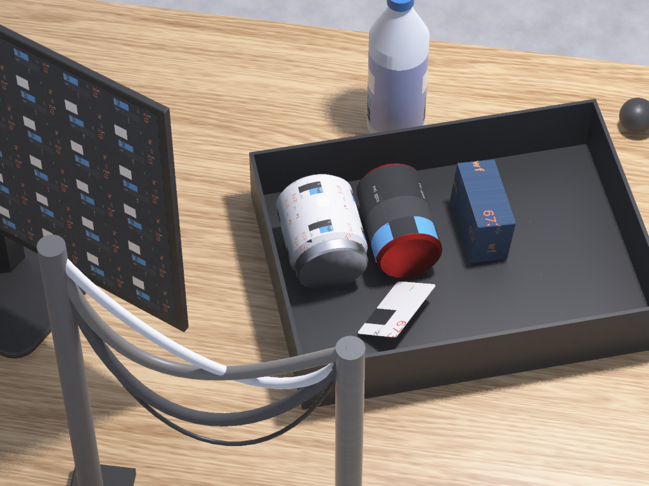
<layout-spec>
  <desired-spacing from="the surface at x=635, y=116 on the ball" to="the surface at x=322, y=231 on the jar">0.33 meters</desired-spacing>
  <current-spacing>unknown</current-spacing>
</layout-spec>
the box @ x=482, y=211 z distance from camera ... 2.3 meters.
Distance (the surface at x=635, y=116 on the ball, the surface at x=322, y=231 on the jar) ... 0.42 meters.
